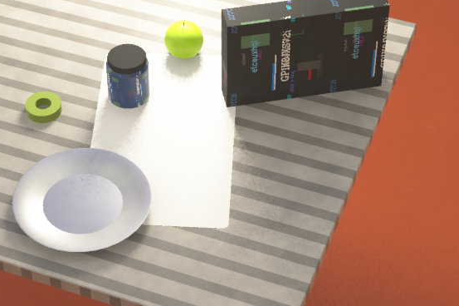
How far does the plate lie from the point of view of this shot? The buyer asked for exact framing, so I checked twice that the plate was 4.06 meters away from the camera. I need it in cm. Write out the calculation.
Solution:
Distance ≈ 406.0 cm (your figure)
Answer: 406.0 cm
